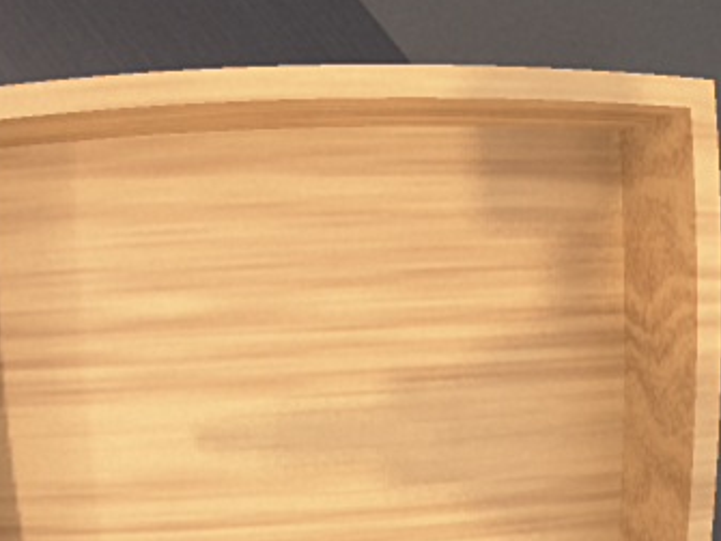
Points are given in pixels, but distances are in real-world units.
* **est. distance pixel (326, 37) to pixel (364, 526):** 13 centimetres
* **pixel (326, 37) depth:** 20 centimetres
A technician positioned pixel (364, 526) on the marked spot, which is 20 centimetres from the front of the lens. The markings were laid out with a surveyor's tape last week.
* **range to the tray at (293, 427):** 20 centimetres
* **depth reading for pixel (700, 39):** 21 centimetres
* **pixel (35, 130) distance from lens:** 17 centimetres
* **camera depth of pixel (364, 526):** 20 centimetres
